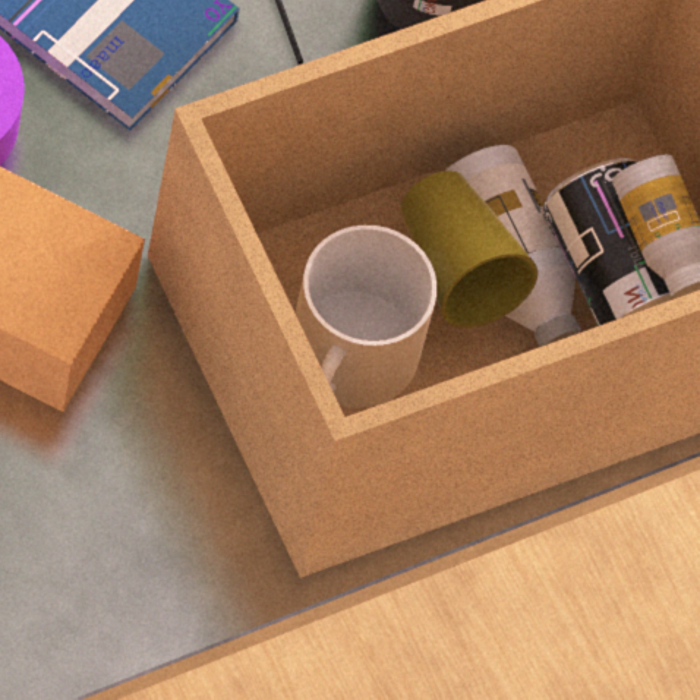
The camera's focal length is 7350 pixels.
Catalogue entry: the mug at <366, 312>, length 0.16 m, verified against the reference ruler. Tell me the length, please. The true length of the mug at <366, 312>, not its pixel size, is 0.16 m.
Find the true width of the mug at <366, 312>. For the mug at <366, 312>, the width is 0.11 m.
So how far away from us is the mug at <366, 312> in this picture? Seen from the camera, the mug at <366, 312> lies at a depth of 6.39 m.
